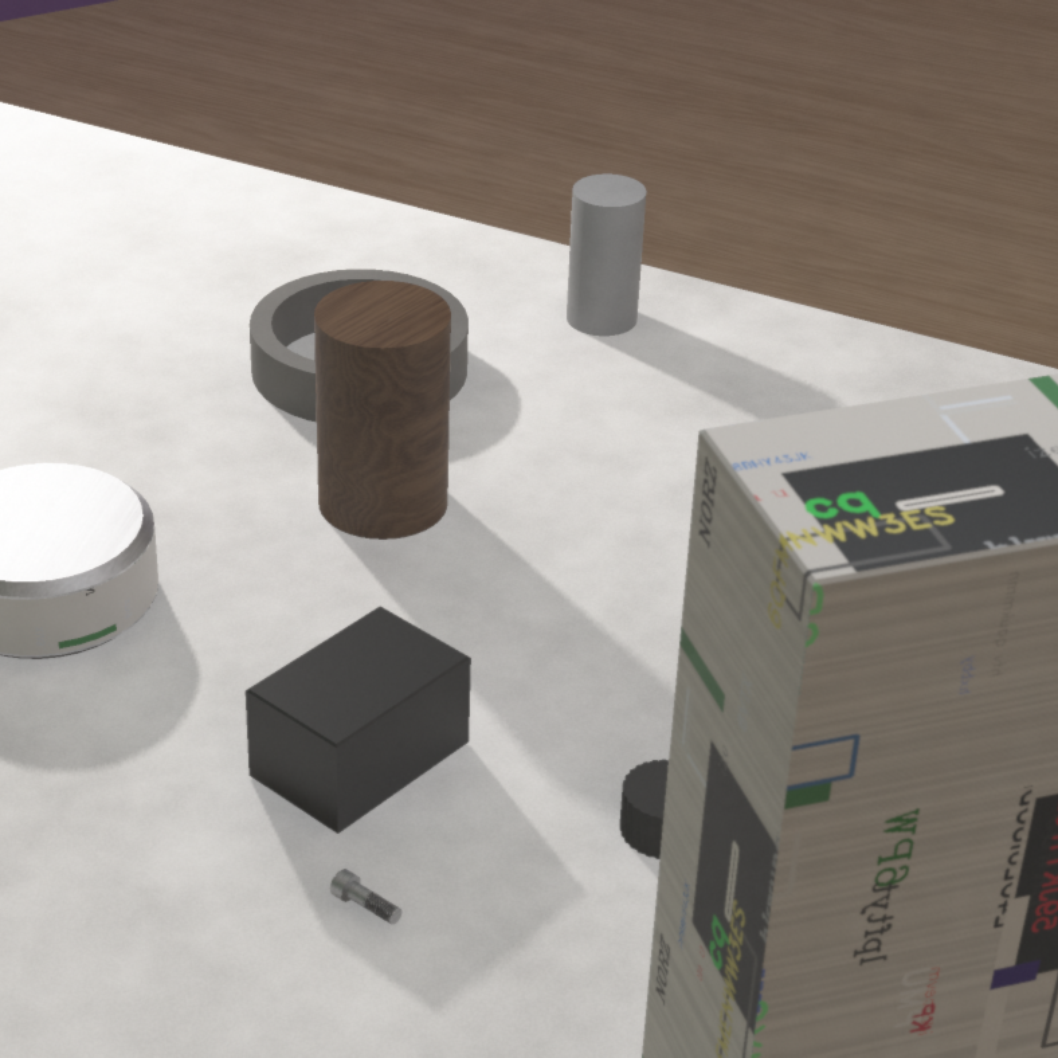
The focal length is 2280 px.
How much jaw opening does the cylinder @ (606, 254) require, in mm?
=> approx. 31 mm
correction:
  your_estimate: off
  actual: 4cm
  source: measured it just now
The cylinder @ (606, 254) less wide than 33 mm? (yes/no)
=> no
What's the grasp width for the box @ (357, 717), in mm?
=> approx. 72 mm
